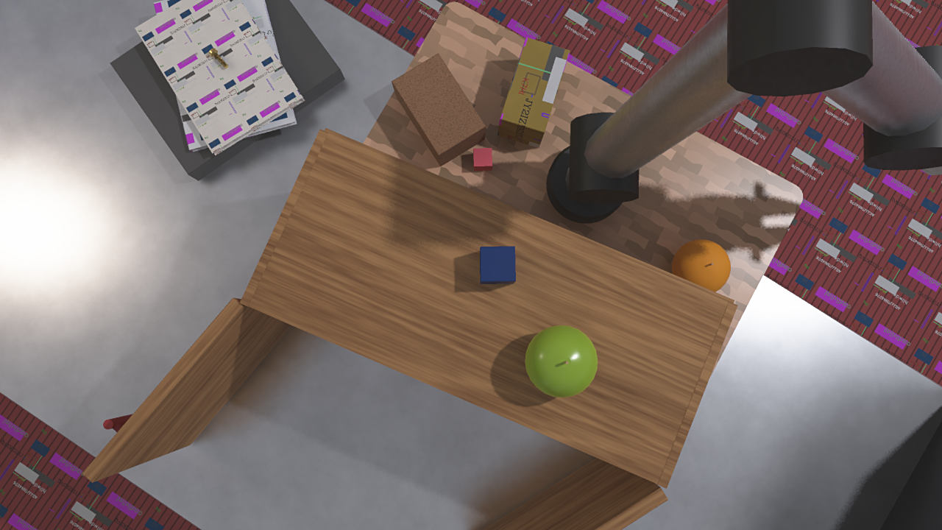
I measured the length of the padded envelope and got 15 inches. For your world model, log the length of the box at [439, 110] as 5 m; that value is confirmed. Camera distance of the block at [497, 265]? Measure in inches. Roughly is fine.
27 inches.

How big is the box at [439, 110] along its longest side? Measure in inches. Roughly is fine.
That 5 m doesn't fit this picture. I'd estimate 5 inches.

